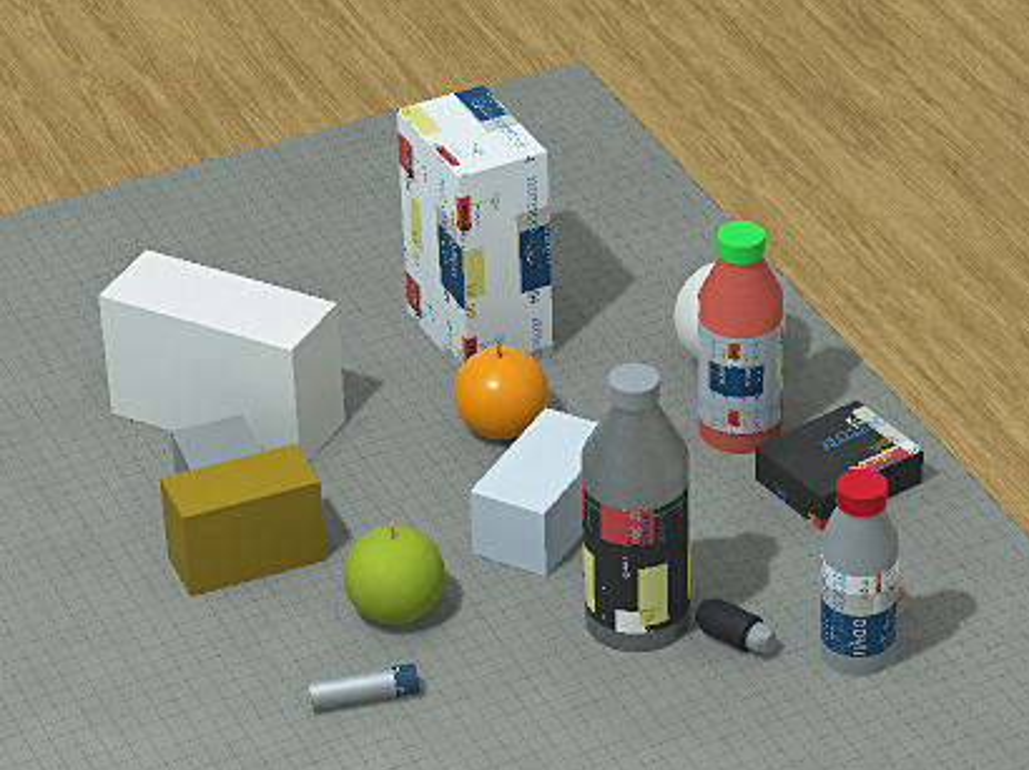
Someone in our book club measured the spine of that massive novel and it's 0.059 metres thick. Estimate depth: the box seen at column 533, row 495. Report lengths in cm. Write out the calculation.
Physical size ≈ 6.5 cm
Endpoints: (476, 483), (581, 497)
Apparent size = √((581 − 476)² + (497 − 483)²) = 106 px
Focal length ≈ 4060 px
Depth = focal length × physical size / apparent size = 4060 × 6.5 / 106 = 249.0 cm
